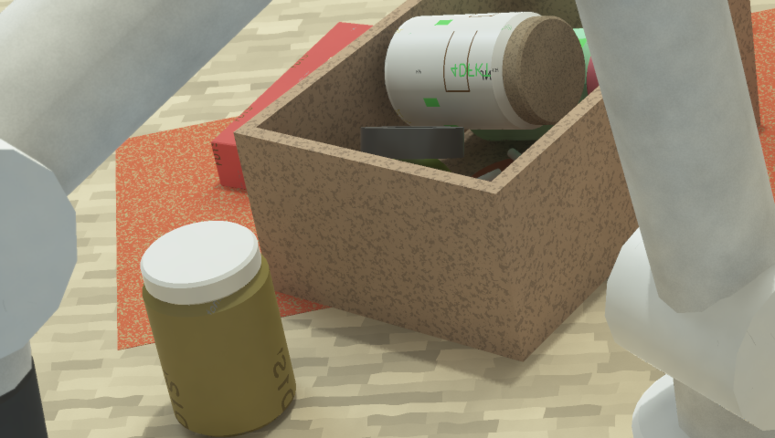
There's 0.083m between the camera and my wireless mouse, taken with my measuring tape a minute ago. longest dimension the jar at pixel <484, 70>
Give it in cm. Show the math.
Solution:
Distance from the camera ≈ 141.7 cm
Edge pixels: (384, 70), (585, 70)
Size in the image = 585 - 384 = 201 px
Focal length ≈ 2170 px
Physical size = distance from the camera × size in the image / focal length = 141.7 × 201 / 2170 = 13.1 cm
